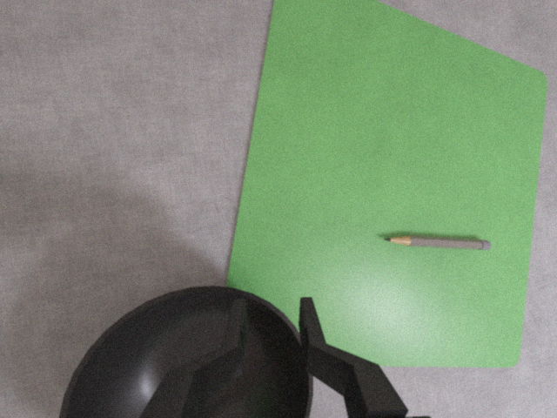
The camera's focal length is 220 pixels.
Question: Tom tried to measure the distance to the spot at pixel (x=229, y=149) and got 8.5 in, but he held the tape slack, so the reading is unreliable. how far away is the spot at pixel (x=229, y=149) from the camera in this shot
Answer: 7.2 in

